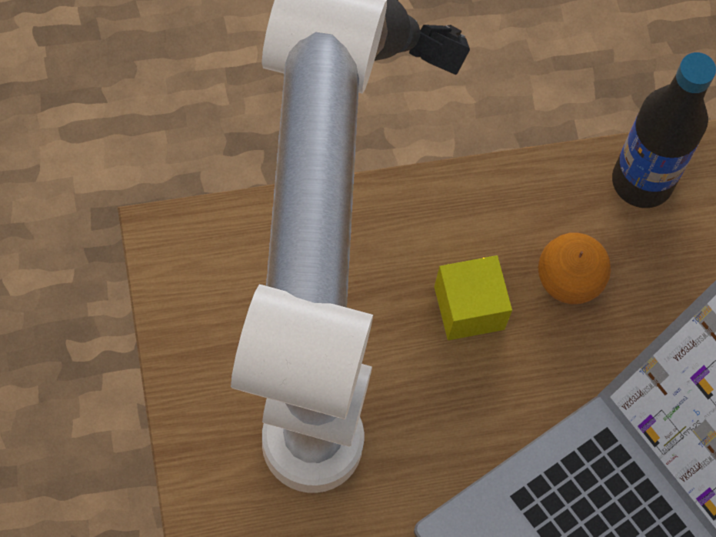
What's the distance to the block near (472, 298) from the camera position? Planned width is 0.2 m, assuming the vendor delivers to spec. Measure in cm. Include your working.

Real size ≈ 6.3 cm
Endpoints: (439, 304), (506, 291)
Apparent size = sqrt((506 - 439)^2 + (304 - 291)^2) = 68 px
Focal length ≈ 1790 px
Depth = focal length * real size / apparent size = 1790 * 6.3 / 68 = 165.8 cm
